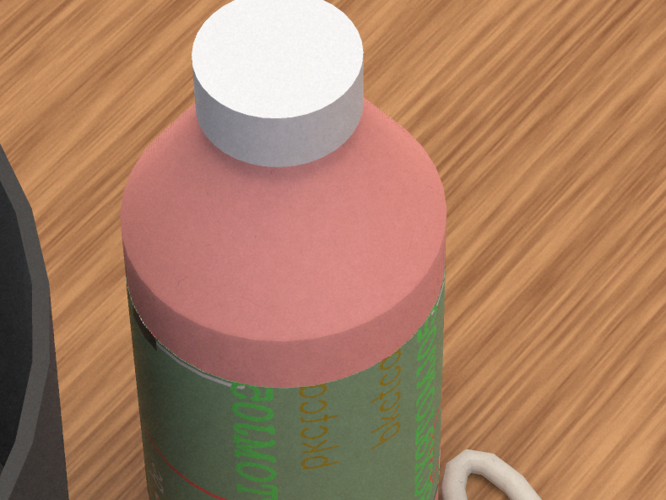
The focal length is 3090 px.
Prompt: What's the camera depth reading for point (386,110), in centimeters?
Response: 72.1

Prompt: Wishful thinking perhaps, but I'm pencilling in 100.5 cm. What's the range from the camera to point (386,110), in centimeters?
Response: 72.1

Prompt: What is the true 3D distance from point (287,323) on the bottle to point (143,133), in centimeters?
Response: 17.2

